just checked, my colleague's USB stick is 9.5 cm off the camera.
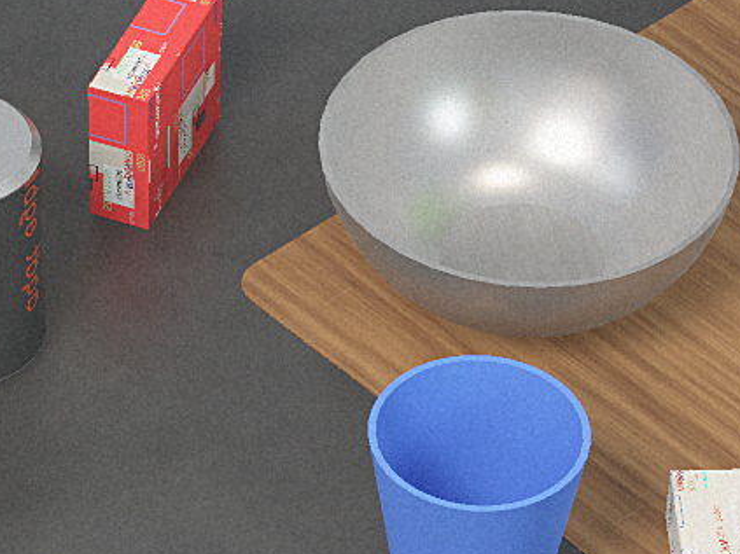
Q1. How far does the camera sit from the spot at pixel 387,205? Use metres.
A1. 2.14 m.

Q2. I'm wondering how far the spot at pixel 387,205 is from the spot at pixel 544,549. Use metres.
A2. 0.24 m.

